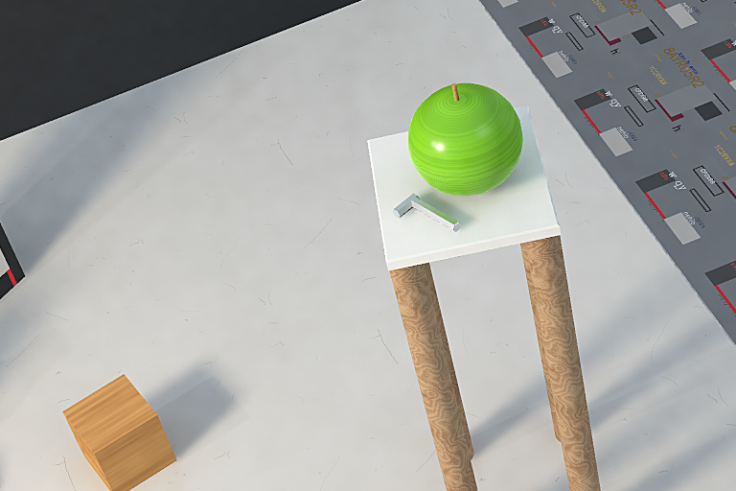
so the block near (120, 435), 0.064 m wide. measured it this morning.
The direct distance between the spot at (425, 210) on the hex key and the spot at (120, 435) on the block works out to 0.382 m.
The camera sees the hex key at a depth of 1.044 m.
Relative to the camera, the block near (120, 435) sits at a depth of 1.329 m.
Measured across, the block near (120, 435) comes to 0.064 m.
